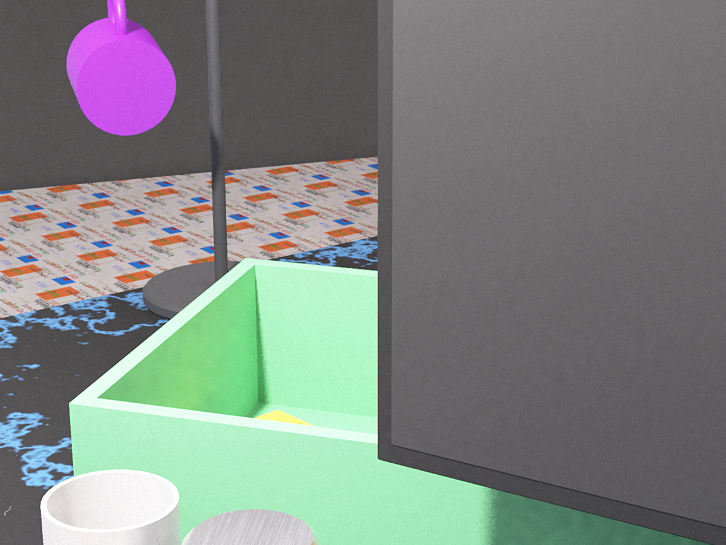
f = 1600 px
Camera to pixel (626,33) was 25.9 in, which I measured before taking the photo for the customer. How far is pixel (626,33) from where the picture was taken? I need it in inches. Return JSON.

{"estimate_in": 25.9}

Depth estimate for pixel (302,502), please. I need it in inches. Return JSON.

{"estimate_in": 34.1}

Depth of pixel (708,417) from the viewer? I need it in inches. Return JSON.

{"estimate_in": 27.1}

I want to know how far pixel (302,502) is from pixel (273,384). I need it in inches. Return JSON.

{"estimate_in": 11.3}

